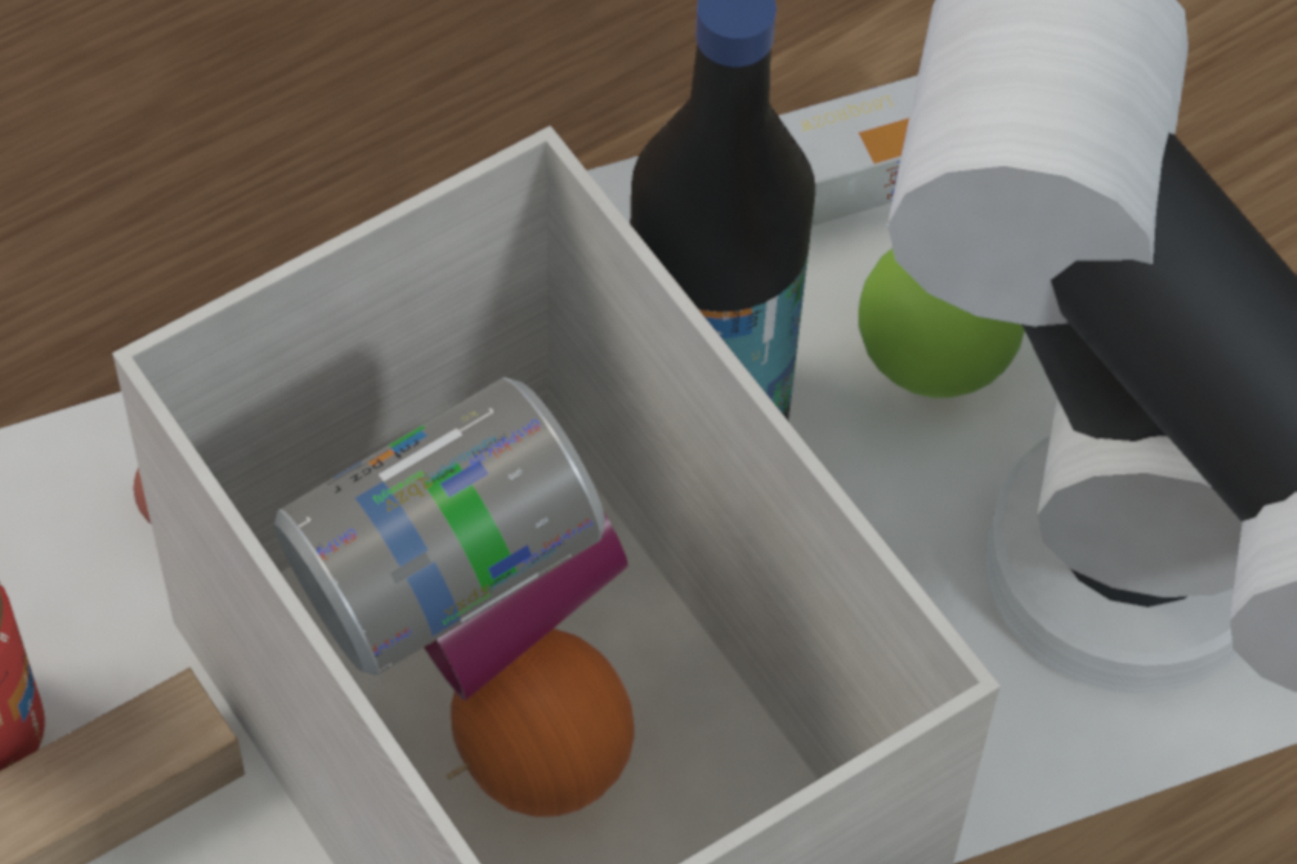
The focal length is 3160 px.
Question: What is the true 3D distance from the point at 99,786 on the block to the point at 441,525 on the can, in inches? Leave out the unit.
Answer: 9

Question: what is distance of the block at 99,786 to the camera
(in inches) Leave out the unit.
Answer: 52.2

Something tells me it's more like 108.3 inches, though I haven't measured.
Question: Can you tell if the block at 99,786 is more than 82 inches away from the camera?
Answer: no

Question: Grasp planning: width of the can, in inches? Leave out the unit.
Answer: 2.8

